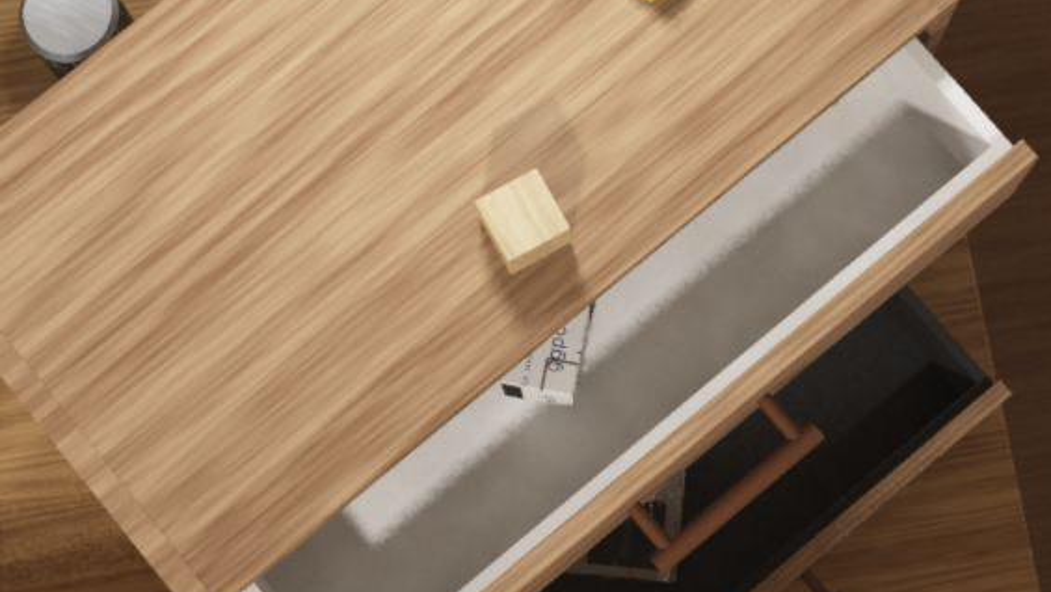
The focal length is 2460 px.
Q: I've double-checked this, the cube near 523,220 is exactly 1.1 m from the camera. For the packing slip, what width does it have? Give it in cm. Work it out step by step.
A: Depth = 110.0 cm, as given
Endpoints: (491, 238), (555, 204)
Apparent size = √((555 − 491)² + (238 − 204)²) = 72 px
Real size = depth × apparent size / focal length = 110.0 × 72 / 2460 = 3.2 cm
